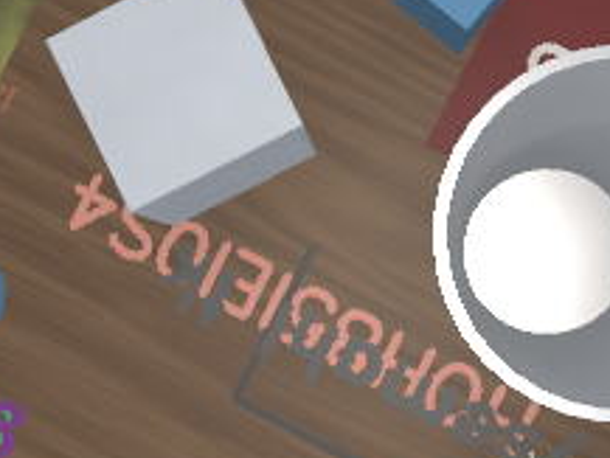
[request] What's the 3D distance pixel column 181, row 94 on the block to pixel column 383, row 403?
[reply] 4.8 in
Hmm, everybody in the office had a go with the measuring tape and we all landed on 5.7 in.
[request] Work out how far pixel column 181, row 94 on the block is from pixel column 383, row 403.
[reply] 5.7 in
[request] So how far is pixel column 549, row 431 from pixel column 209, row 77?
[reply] 7.4 in
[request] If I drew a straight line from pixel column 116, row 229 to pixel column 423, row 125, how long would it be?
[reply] 5.2 in
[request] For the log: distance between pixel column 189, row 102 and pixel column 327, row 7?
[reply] 3.7 in
